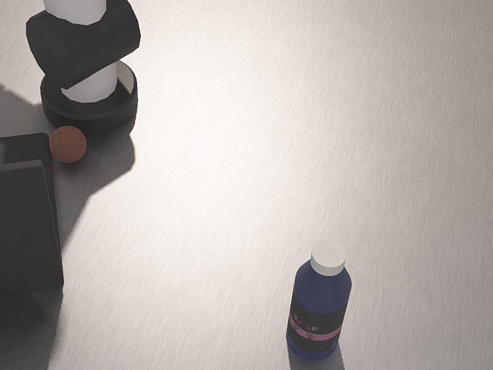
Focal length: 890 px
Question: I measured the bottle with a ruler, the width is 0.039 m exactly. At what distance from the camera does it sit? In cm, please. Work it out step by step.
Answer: Physical size = 3.9 cm, as given
Endpoints: (292, 294), (346, 306)
Size in pixels = √((346 - 292)² + (306 - 294)²) = 55 px
Depth = focal length · physical size / size in pixels = 890 · 3.9 / 55 = 63.1 cm
